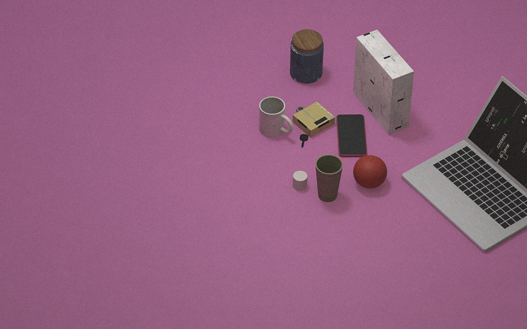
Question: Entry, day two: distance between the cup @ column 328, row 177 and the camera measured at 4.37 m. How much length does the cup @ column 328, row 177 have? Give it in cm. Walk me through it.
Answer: Depth = 437.0 cm (from the question)
Edges: (329, 154), (329, 201)
Span in the image = 201 - 154 = 47 px
Focal length ≈ 1840 px
Real span = depth · span in the image / focal length = 437.0 · 47 / 1840 = 11.2 cm
